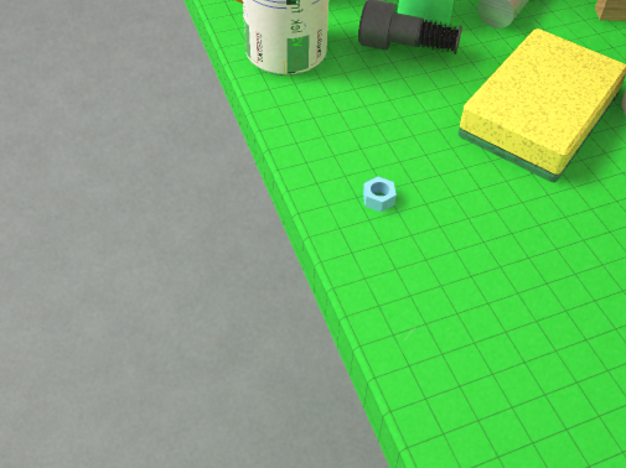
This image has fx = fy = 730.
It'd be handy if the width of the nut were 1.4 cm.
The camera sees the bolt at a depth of 47.2 cm.
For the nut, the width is 1.7 cm.
